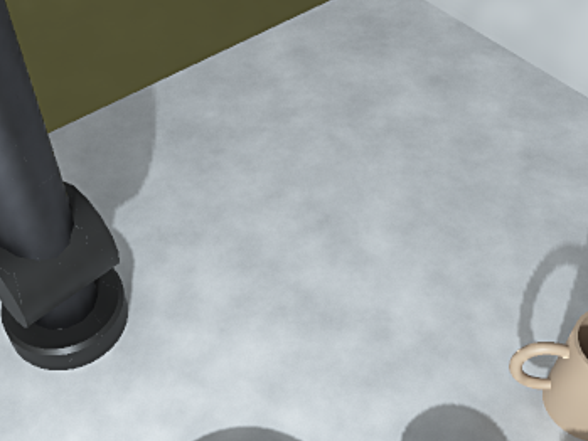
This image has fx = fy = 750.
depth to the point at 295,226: 79.2 cm
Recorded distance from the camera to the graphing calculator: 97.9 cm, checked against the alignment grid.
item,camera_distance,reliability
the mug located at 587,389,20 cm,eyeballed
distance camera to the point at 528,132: 88.7 cm
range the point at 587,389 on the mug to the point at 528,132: 36.7 cm
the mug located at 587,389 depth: 60.3 cm
